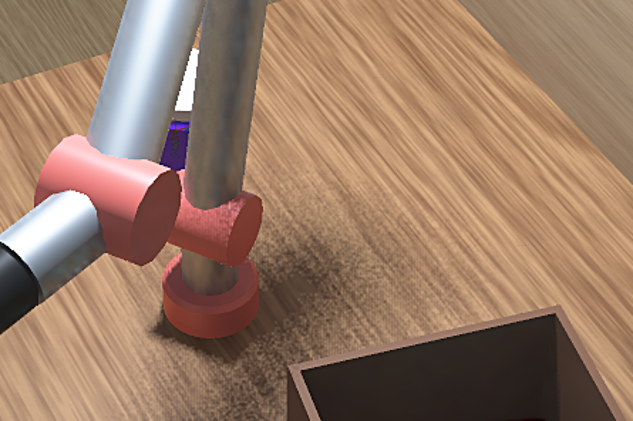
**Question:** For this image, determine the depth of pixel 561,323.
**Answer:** Roughly 4.1 ft

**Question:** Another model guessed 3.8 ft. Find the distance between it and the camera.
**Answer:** Roughly 4.1 ft

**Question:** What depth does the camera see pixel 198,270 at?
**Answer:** Roughly 4.5 ft

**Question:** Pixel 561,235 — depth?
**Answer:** Roughly 4.9 ft

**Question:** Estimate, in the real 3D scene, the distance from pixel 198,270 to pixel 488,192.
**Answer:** Roughly 1 ft

